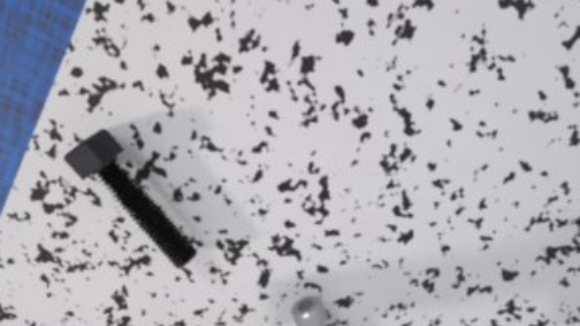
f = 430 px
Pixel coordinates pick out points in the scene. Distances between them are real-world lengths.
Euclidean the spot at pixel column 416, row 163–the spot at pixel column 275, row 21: 64 millimeters
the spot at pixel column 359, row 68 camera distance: 137 millimeters
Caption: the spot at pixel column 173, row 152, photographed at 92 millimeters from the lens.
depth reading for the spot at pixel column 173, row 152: 92 millimeters
